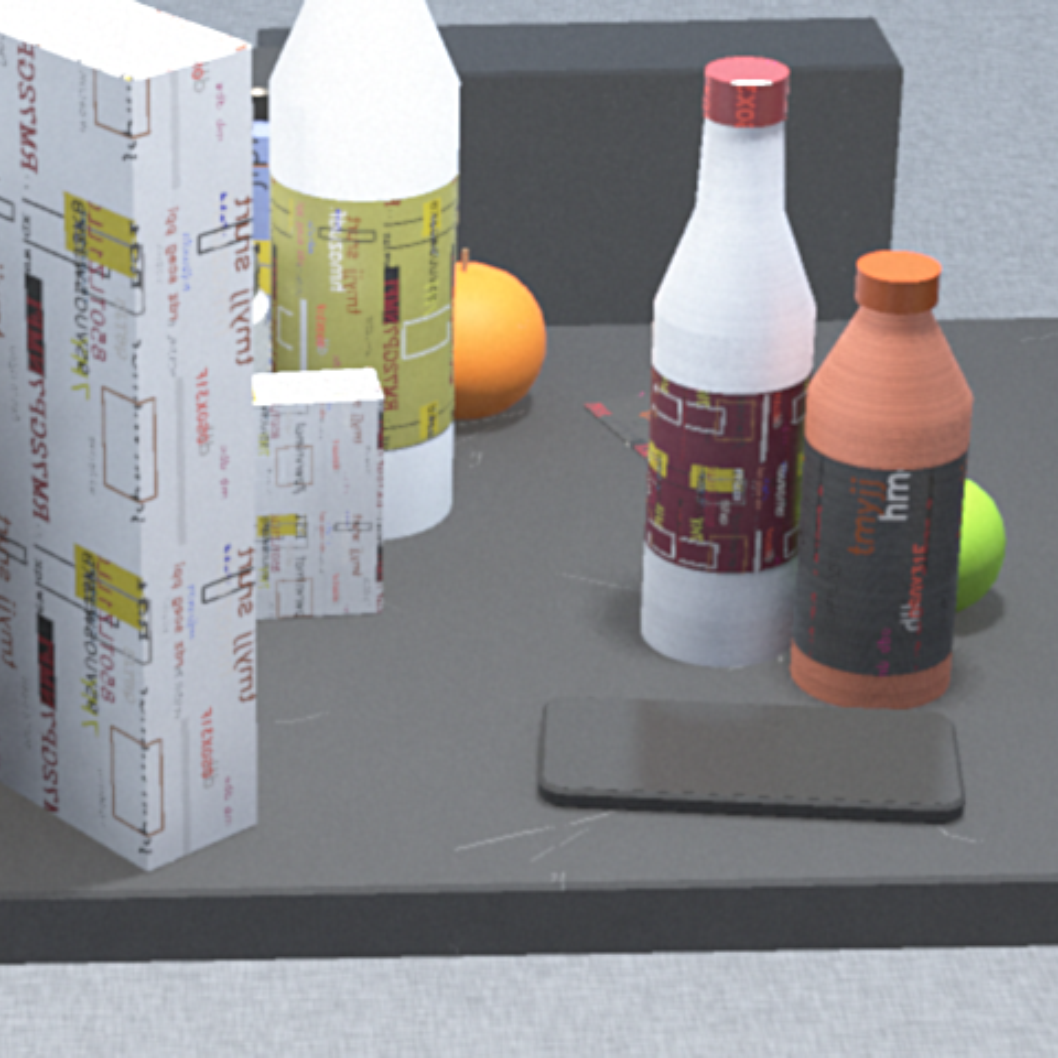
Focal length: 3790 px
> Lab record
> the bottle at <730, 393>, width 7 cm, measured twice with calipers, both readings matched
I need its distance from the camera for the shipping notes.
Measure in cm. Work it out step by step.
Actual size ≈ 7.0 cm (your figure)
Edges: (654, 357), (812, 366)
Size in the image = √((812 - 654)² + (366 - 357)²) = 158 px
Distance from the camera = focal length × actual size / size in the image = 3790 × 7.0 / 158 = 167.9 cm
